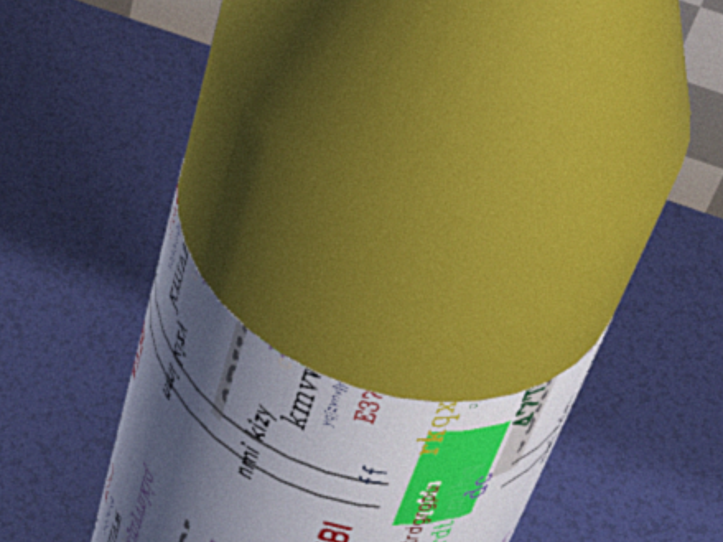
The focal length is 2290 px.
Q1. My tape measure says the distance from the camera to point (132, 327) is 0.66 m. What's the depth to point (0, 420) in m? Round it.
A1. 0.63 m

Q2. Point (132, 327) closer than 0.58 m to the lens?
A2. no

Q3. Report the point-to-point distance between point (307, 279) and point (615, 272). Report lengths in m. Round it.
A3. 0.06 m

